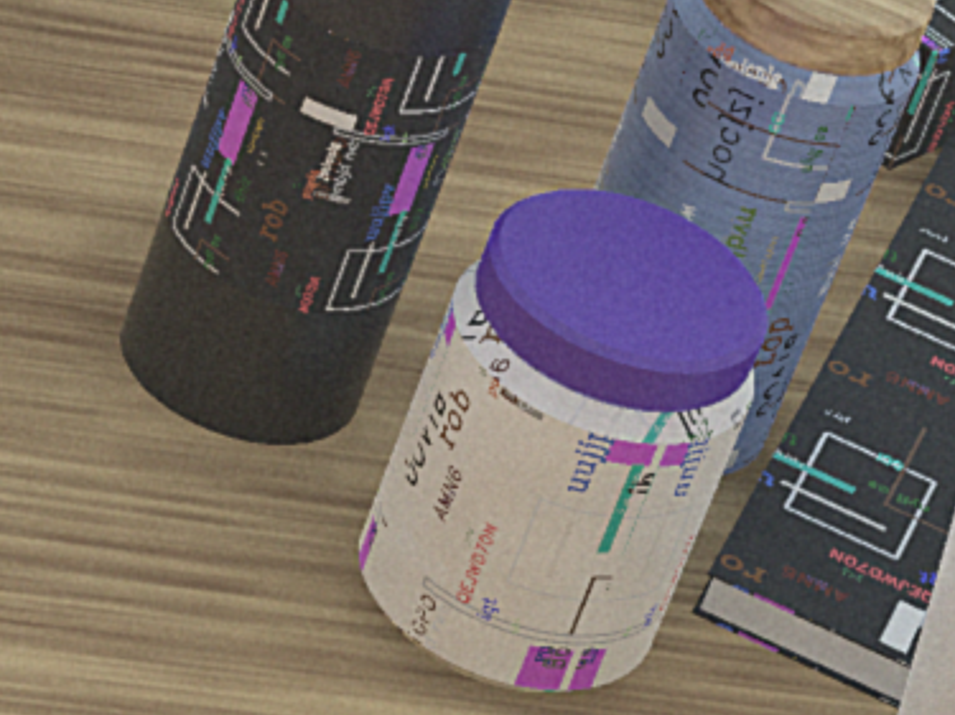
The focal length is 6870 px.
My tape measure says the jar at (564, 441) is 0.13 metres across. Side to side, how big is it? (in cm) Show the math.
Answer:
Actual size = 13.0 cm (given)
So the width is 13.0 cm.
